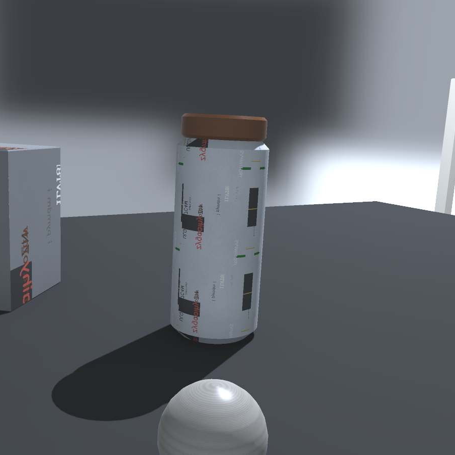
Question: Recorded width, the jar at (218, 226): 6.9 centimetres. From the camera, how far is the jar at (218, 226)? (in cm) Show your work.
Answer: Physical size = 6.9 cm (given)
Edge pixels: (174, 226), (263, 231)
Apparent size = √((263 − 174)² + (231 − 226)²) = 89 px
Focal length ≈ 550 px
Distance from the camera = focal length × physical size ÷ apparent size = 550 × 6.9 ÷ 89 = 42.6 cm
